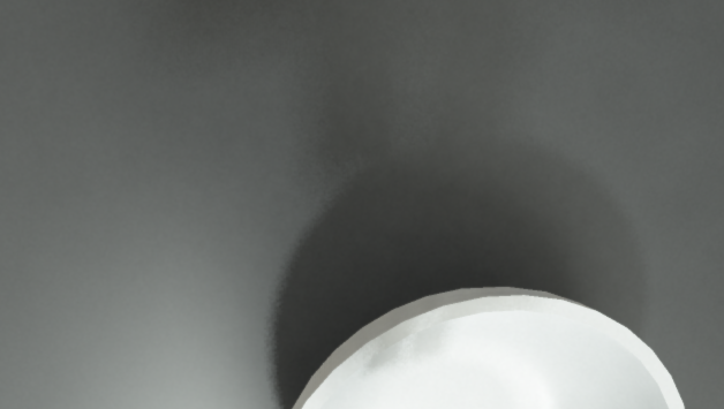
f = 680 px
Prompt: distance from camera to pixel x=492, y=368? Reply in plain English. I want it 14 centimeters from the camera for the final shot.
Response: The depth is 15.8 centimeters.

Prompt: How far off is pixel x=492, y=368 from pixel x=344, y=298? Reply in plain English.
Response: Around 3.9 centimeters.

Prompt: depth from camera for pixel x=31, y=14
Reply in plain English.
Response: Looks like 12.4 centimeters.

